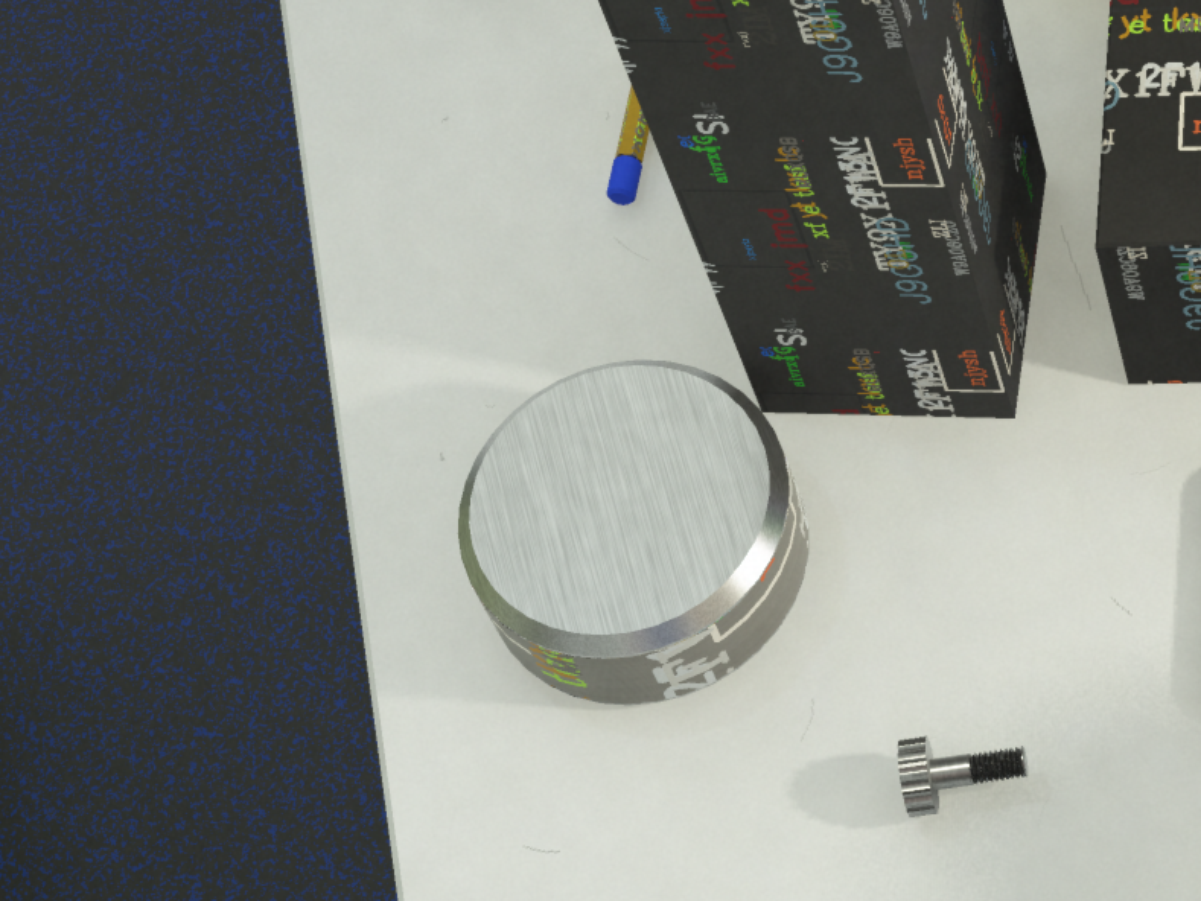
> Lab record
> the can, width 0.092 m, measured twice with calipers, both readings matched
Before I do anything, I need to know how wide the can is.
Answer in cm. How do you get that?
True size = 9.2 cm (as stated)
Answer: 9.2 cm
